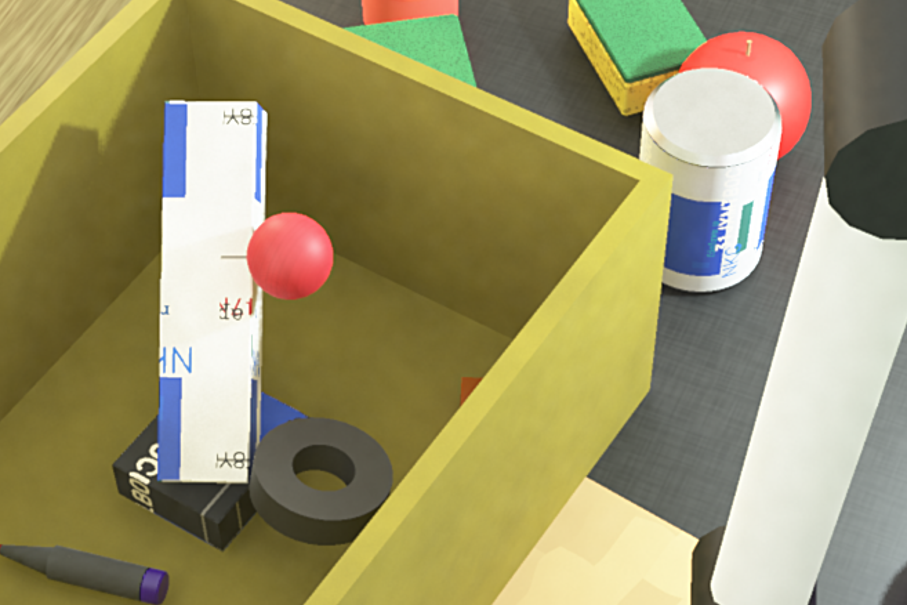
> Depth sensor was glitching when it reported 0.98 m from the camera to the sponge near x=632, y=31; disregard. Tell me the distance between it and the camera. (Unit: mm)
~1289 mm
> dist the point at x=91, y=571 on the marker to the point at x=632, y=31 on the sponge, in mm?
~481 mm
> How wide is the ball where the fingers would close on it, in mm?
~41 mm
